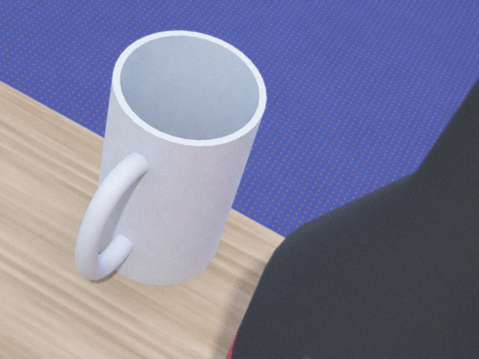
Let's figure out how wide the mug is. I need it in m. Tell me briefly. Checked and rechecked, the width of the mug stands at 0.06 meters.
0.06 meters wide.
